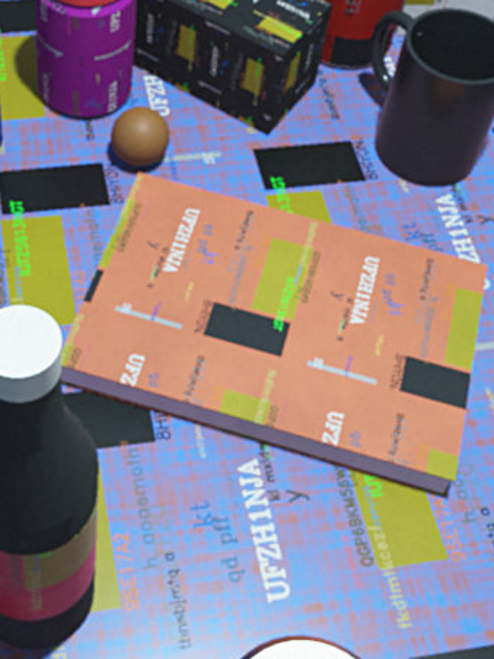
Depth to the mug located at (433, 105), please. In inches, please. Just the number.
28.3
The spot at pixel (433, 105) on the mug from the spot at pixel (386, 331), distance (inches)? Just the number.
6
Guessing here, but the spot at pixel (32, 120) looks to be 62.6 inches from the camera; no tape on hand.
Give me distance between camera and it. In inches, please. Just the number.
30.3
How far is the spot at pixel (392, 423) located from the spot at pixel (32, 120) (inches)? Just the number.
12.9
